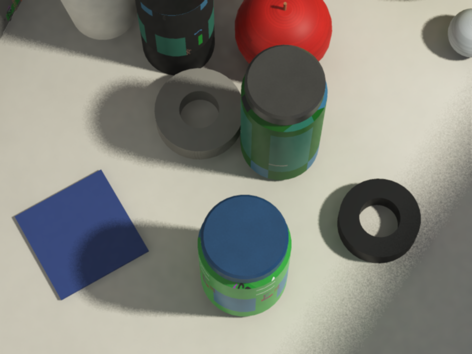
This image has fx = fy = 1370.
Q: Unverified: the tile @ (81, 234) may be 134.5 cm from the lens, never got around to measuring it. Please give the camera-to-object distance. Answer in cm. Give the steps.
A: True size ≈ 7.8 cm
Edges: (37, 258), (124, 210)
Size in the image = √((124 − 37)² + (258 − 210)²) = 99 px
Distance = focal length × true size ÷ size in the image = 1370 × 7.8 ÷ 99 = 107.9 cm
